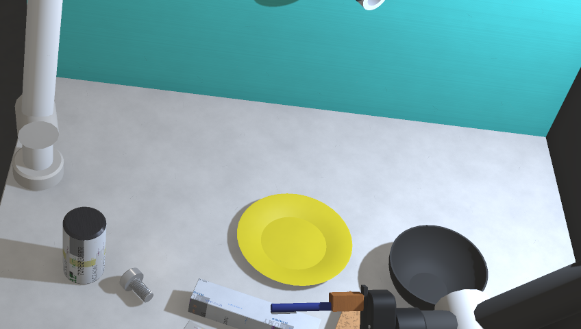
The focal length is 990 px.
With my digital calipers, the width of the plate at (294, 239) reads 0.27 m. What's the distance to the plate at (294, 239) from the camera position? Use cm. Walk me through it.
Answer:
Real size ≈ 27.0 cm (from the question)
Edge pixels: (239, 221), (349, 257)
Apparent size = √((349 - 239)² + (257 - 221)²) = 116 px
Distance from the camera = focal length × real size / apparent size = 990 × 27.0 / 116 = 230.4 cm
